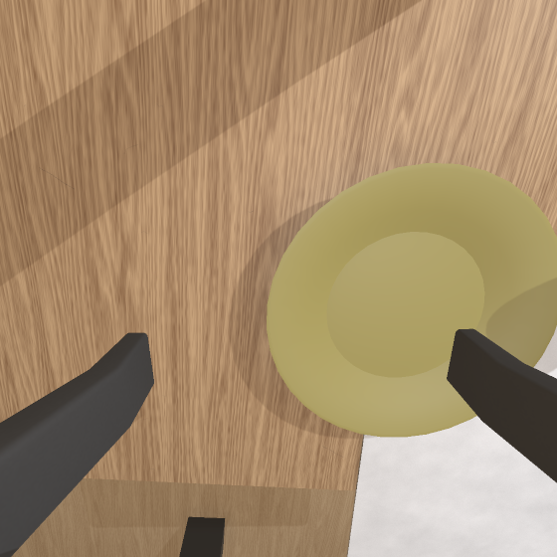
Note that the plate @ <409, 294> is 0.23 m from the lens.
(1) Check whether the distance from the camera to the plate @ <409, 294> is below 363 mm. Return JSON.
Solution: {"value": true}
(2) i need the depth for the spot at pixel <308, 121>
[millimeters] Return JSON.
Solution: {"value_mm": 199}
